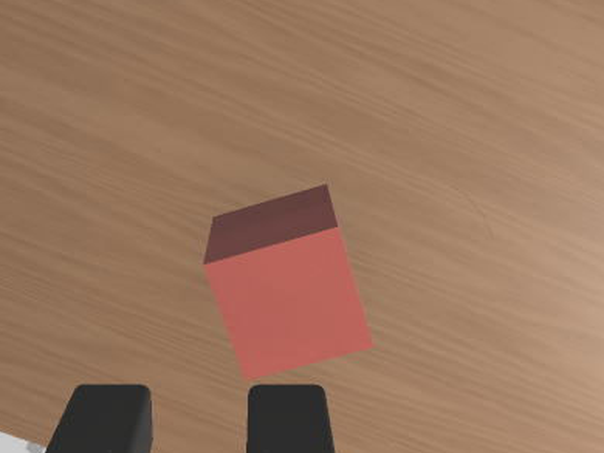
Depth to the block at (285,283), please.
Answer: 21.2 cm
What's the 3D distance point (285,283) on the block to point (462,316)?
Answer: 8.4 cm
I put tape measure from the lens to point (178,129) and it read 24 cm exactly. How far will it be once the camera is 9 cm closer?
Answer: 15 cm
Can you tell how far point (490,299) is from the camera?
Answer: 26.9 cm
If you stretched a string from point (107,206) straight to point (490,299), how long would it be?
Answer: 14.4 cm
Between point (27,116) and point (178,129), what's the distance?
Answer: 5.2 cm
